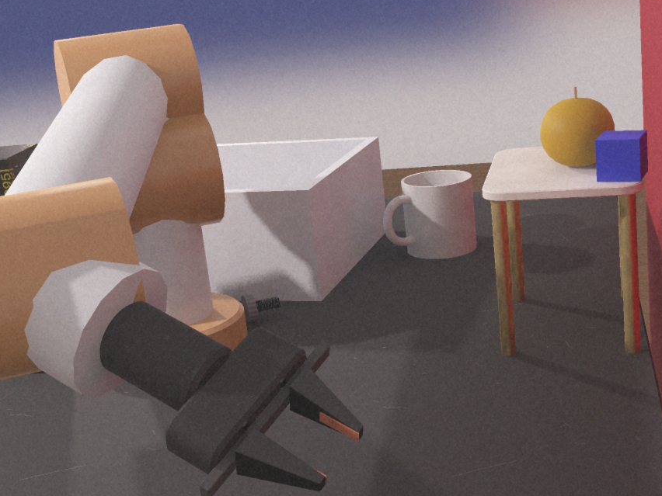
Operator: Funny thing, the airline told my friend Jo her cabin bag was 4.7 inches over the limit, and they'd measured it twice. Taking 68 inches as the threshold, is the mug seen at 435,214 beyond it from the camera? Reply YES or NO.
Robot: NO
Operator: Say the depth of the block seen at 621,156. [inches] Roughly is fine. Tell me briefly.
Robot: The depth at the block seen at 621,156 is 35 inches.
